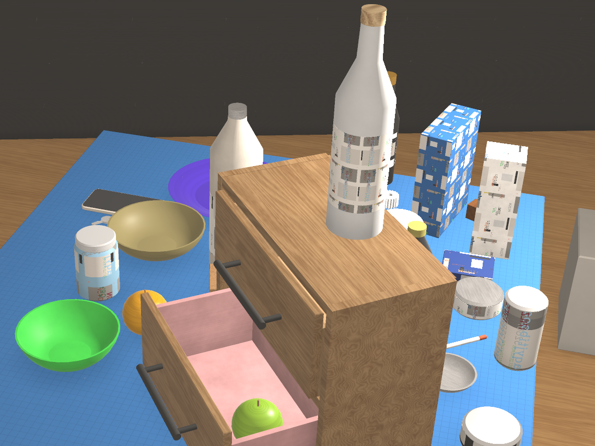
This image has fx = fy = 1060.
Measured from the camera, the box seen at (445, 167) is 1.9 m away.
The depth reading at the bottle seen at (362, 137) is 1.3 m.
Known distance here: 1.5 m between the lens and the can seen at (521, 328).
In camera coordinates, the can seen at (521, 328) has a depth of 1.5 m.
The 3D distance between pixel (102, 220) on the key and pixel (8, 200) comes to 1.78 m.
